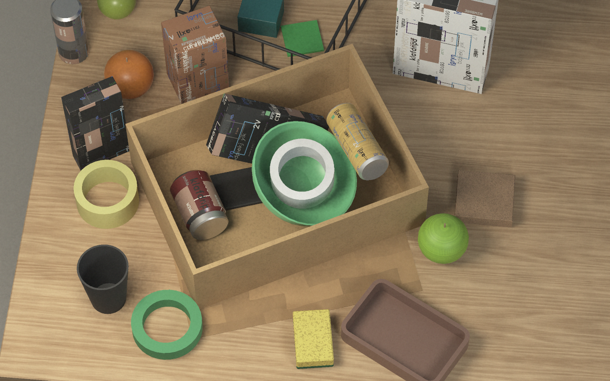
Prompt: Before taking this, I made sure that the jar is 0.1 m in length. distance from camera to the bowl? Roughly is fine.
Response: 2.8 m

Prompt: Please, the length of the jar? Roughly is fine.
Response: 0.1 m

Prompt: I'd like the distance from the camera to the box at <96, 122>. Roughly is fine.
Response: 2.8 m

